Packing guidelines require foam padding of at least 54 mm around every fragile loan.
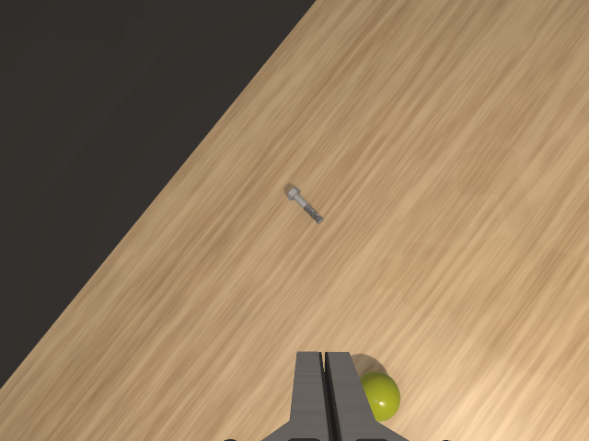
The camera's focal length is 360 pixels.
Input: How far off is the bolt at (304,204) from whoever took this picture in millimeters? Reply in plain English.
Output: It's about 368 mm away.
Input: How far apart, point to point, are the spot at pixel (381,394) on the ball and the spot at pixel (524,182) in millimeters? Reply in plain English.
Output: The distance is about 240 mm.
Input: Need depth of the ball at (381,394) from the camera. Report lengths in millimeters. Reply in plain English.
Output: I'd say 297 mm.
